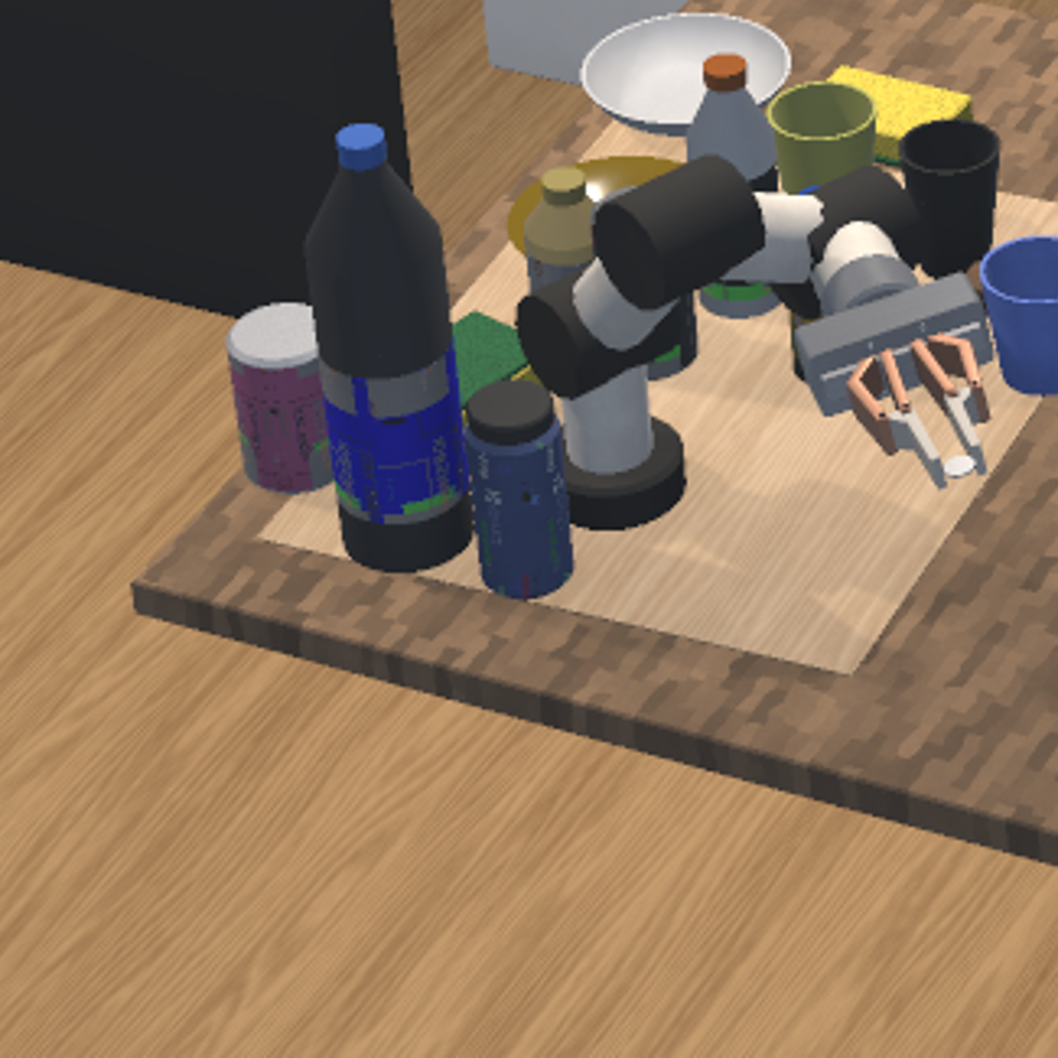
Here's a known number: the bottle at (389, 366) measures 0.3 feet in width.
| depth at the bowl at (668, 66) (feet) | 14.6 |
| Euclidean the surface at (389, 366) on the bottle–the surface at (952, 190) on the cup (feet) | 1.7 |
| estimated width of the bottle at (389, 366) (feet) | 0.3 |
